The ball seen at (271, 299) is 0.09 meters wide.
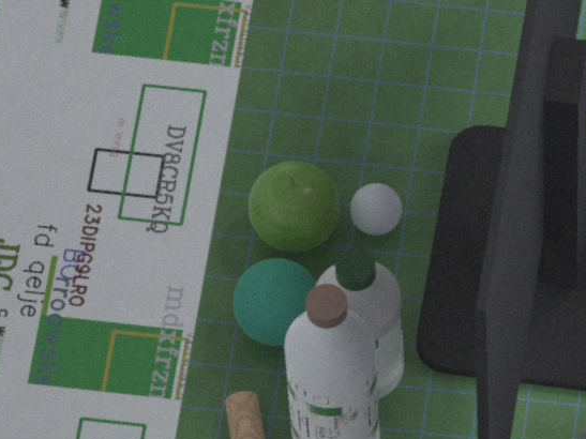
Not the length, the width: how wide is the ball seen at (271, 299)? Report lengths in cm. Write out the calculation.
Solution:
Real size = 9.0 cm (from the question)
No estimate is needed, so the answer is 9.0 cm.
